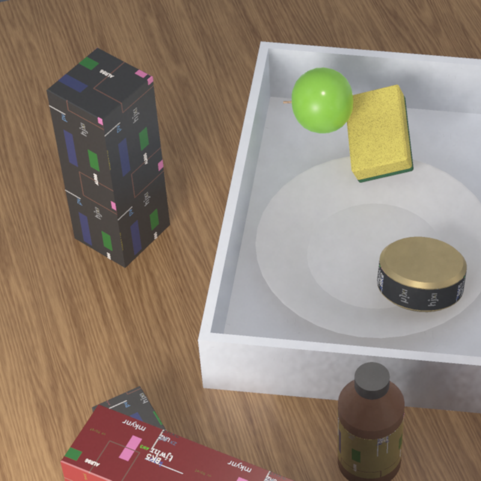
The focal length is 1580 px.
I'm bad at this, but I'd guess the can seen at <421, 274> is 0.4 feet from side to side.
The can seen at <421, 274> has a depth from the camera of 4.9 feet.
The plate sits 5.3 feet from the camera.
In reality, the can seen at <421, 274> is 0.3 feet wide.
